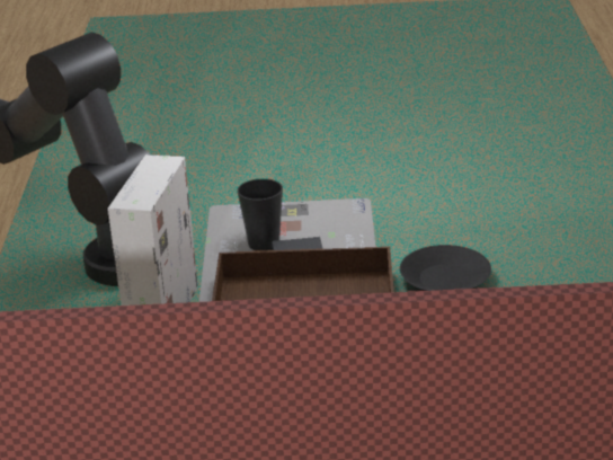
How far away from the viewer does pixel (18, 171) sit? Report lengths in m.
3.83 m.

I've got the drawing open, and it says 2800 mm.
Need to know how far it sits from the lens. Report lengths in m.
2.8 m.

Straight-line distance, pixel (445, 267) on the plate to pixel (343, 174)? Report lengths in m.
0.28 m.

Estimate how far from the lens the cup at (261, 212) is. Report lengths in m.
1.54 m.

